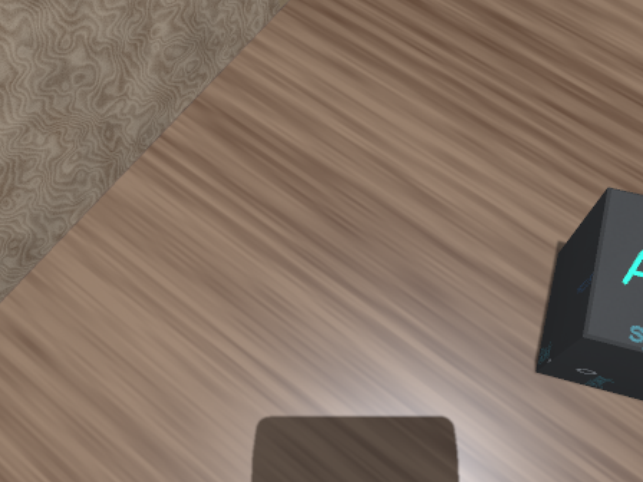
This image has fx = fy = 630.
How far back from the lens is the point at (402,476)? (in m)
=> 0.181 m
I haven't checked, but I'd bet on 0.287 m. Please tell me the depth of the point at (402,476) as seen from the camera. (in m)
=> 0.181 m
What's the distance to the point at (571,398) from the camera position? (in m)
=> 0.184 m
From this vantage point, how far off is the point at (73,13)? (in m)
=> 0.444 m
